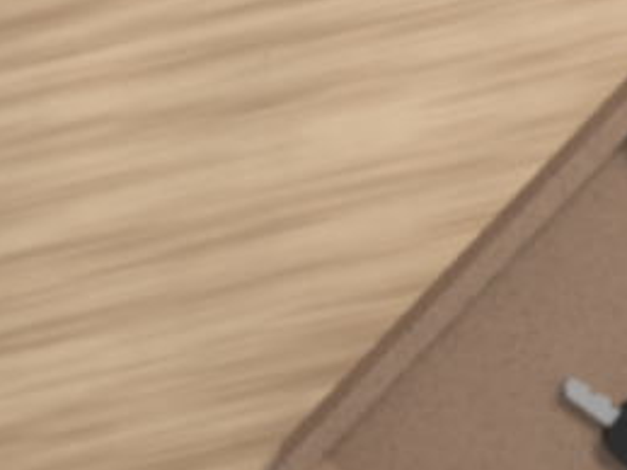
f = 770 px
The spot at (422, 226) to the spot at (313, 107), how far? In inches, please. approx. 2 inches
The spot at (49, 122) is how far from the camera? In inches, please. approx. 9.7 inches
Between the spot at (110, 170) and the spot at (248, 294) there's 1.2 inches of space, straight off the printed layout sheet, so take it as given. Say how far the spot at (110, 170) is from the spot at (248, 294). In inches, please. 1.2 inches
